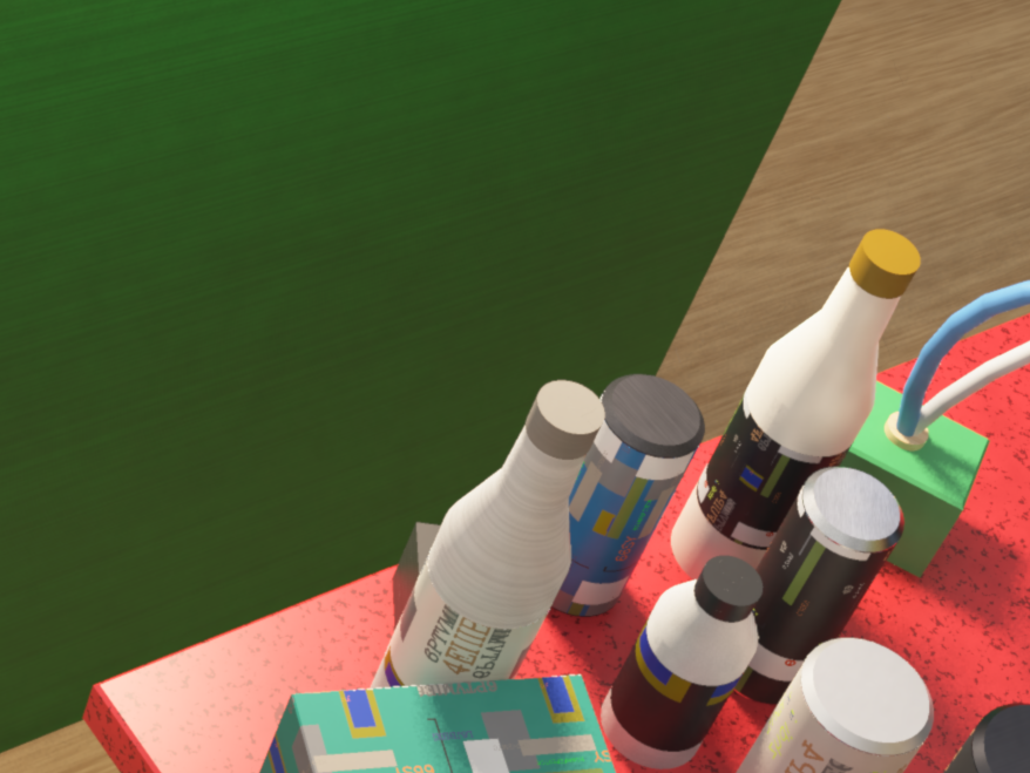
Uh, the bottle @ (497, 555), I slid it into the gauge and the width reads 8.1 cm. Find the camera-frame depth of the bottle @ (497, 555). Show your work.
Actual size = 8.1 cm (given)
Edge pixels: (443, 522), (565, 576)
Size in pixels = √((565 - 443)² + (576 - 522)²) = 133 px
Focal length ≈ 2730 px
Distance from the camera = focal length · actual size / size in pixels = 2730 · 8.1 / 133 = 166.3 cm
